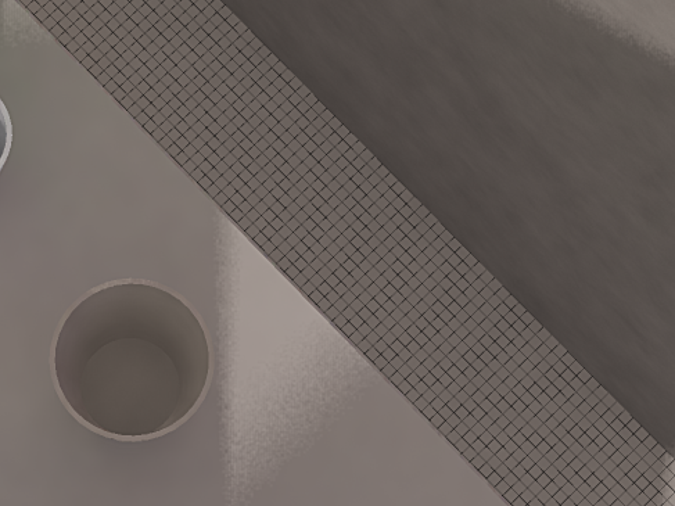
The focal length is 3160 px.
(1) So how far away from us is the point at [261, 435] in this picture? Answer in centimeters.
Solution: 180 cm
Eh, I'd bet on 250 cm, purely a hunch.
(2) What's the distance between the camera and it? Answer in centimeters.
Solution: 180 cm
